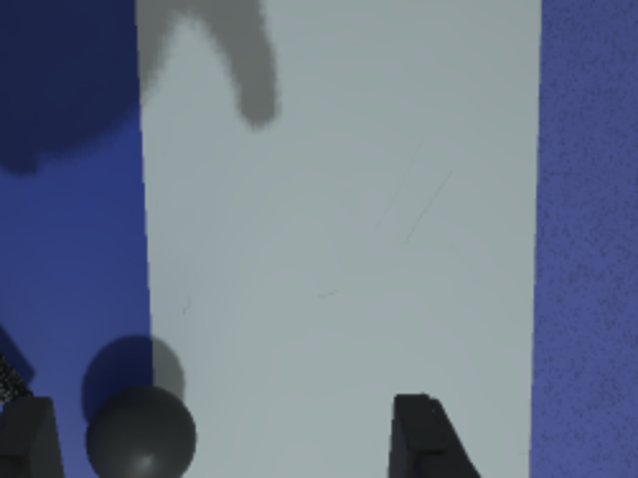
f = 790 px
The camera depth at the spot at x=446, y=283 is 346 millimeters.
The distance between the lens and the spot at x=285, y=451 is 323 millimeters.
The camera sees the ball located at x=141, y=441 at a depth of 260 millimeters.
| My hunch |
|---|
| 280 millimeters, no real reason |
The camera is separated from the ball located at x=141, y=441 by 260 millimeters.
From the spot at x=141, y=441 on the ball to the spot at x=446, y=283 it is 152 millimeters.
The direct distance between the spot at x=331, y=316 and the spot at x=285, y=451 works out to 60 millimeters.
